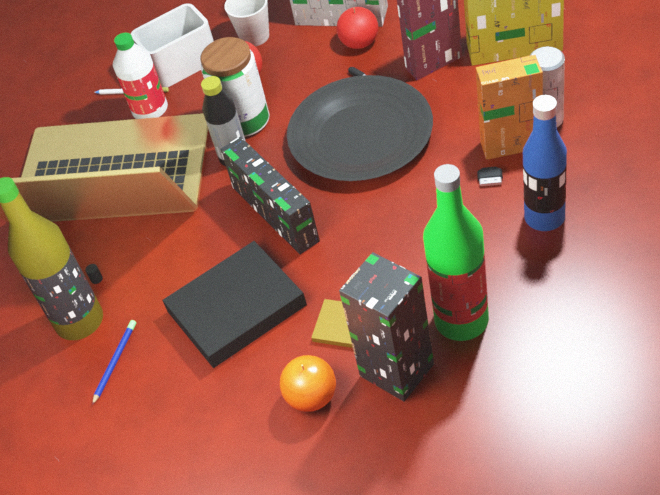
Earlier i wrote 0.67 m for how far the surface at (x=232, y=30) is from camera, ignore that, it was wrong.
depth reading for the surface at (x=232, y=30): 2.02 m
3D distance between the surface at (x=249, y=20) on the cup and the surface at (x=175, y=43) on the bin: 0.14 m
